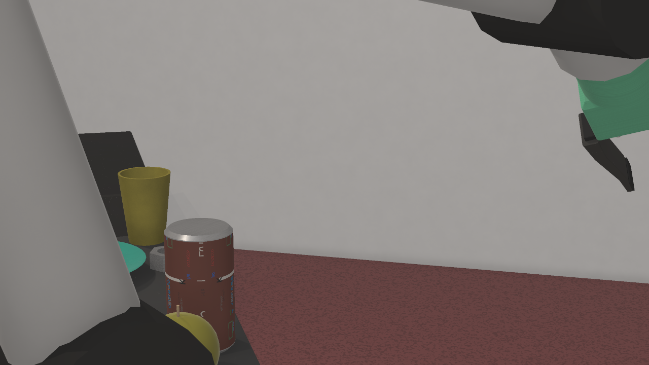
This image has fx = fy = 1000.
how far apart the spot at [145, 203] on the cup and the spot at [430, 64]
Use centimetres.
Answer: around 236.6 centimeters
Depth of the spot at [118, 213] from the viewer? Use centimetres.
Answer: around 242.7 centimeters
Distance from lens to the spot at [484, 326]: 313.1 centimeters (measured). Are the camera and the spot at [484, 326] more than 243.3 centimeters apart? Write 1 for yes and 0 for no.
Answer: 1
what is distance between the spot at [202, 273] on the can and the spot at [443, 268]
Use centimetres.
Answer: around 278.8 centimeters
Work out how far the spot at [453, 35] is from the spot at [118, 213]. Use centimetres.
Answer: around 152.6 centimeters
